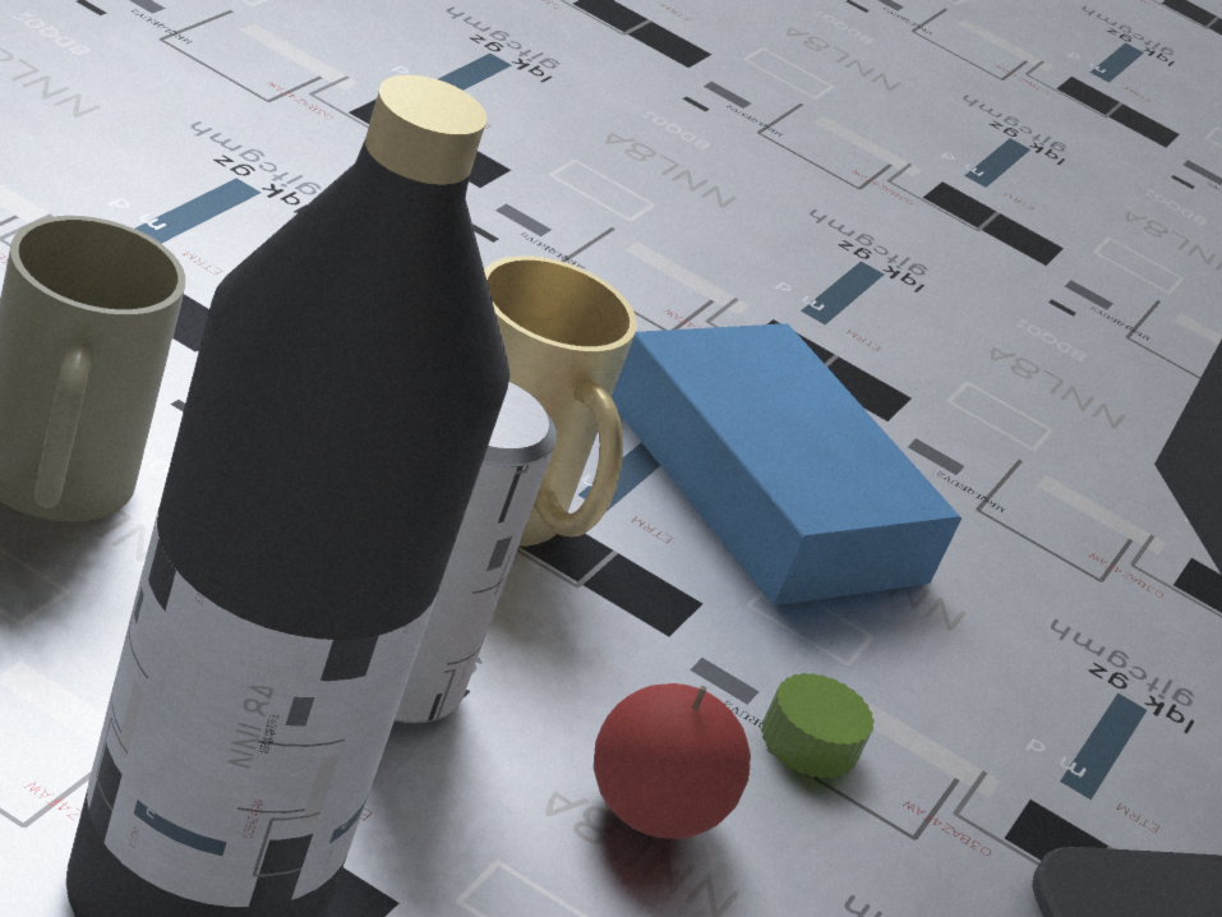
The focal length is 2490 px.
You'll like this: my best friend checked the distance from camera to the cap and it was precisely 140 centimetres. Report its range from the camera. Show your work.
Depth = 140.0 cm (as stated)
So the depth is 140.0 cm.
